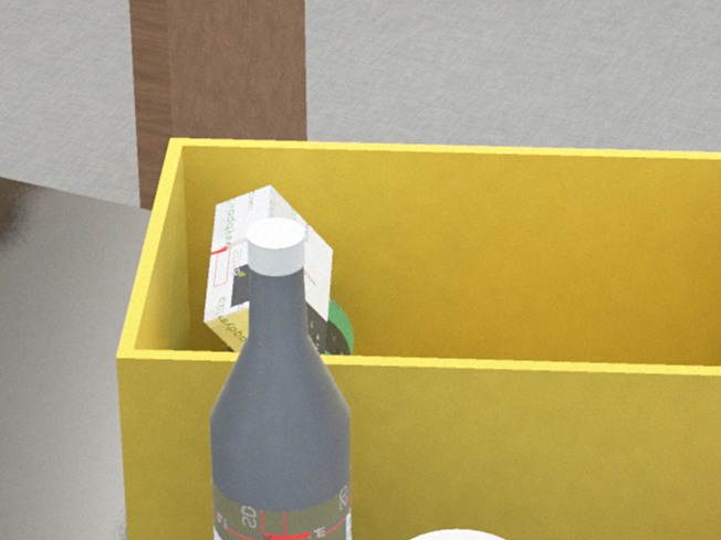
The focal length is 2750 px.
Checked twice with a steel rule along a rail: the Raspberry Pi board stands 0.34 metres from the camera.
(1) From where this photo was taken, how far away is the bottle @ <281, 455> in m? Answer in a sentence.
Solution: The range from the camera to the bottle @ <281, 455> is 1.45 metres.
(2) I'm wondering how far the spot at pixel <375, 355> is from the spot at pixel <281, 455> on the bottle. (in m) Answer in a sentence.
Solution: The spot at pixel <281, 455> on the bottle and the spot at pixel <375, 355> are 0.41 metres apart.
